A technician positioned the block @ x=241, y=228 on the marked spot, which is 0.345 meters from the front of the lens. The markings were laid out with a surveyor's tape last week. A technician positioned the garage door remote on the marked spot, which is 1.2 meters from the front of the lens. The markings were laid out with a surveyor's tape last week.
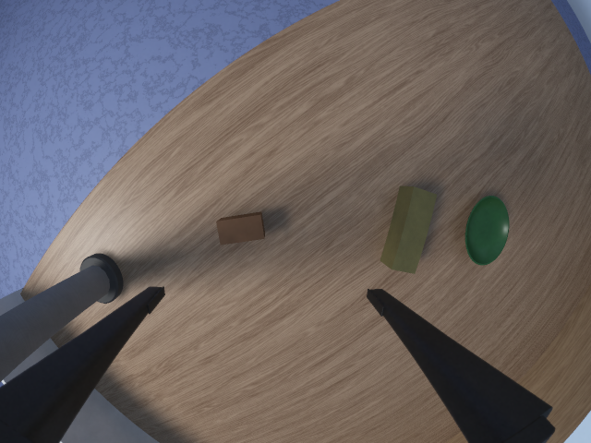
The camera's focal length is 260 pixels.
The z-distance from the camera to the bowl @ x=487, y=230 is 0.42 meters.
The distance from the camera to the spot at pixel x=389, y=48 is 0.36 meters.
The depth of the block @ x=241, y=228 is 0.345 meters.
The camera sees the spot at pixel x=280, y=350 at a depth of 0.419 meters.
